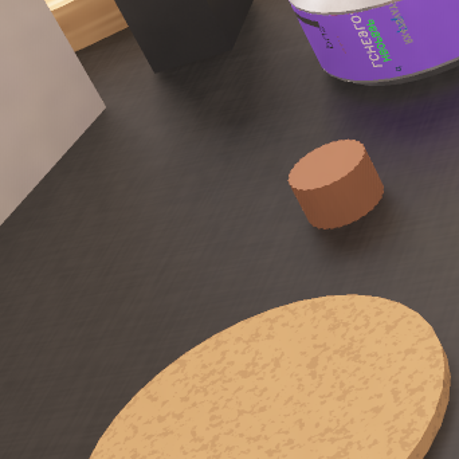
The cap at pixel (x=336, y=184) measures 23 millimeters across.
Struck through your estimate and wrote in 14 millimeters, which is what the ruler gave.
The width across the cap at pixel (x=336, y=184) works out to 14 millimeters.
